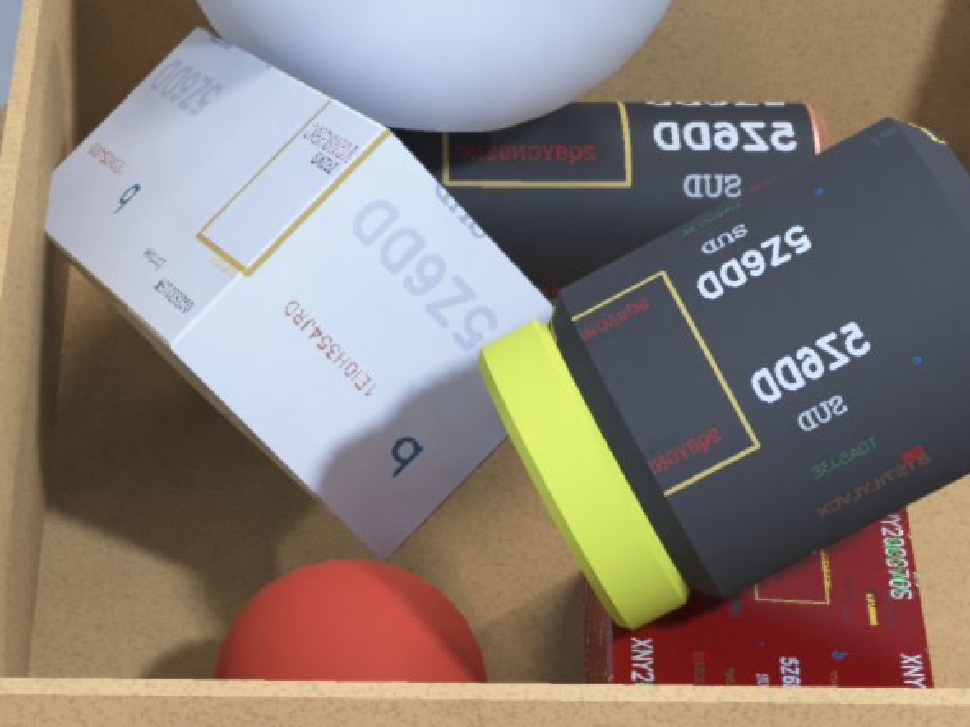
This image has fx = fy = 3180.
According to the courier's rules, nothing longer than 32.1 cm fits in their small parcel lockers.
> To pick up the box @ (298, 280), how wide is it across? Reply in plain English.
The box @ (298, 280) measures 6.7 cm across.
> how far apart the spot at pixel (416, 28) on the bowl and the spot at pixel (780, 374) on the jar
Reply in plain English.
In the real scene, the spot at pixel (416, 28) on the bowl and the spot at pixel (780, 374) on the jar are separated by 18.2 cm, point to point.
